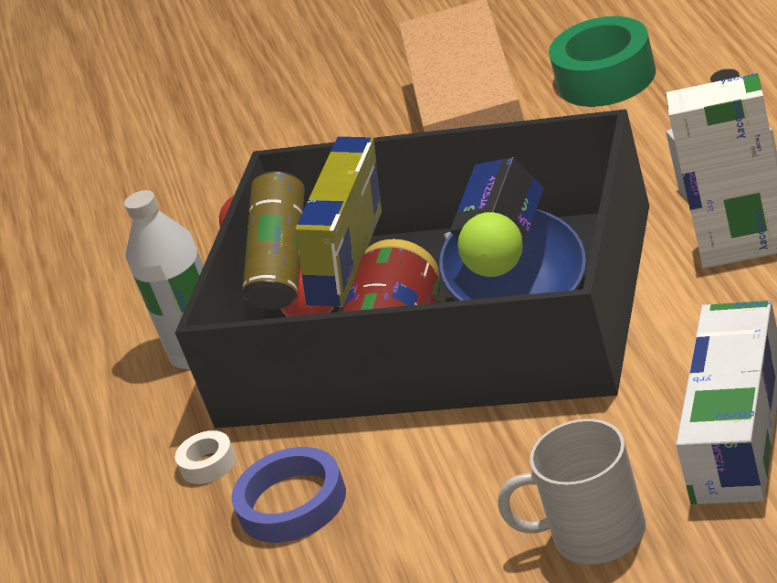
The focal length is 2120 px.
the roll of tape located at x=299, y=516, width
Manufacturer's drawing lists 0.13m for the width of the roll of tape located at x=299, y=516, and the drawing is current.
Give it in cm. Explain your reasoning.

True span = 13.0 cm (as stated)
So the width is 13.0 cm.
